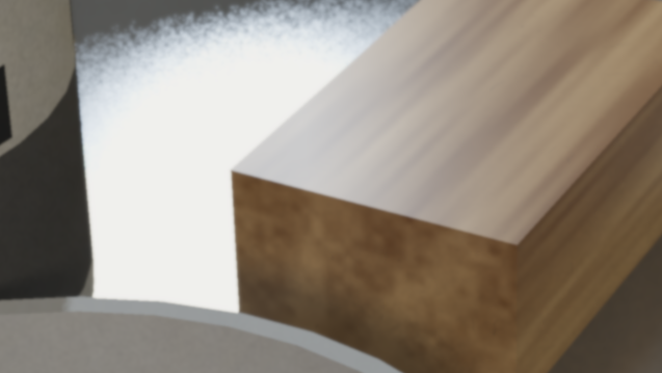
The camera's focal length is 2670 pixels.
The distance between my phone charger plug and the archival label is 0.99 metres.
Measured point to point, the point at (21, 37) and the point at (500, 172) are 0.062 metres apart.
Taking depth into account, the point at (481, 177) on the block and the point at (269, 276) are 0.03 metres apart.
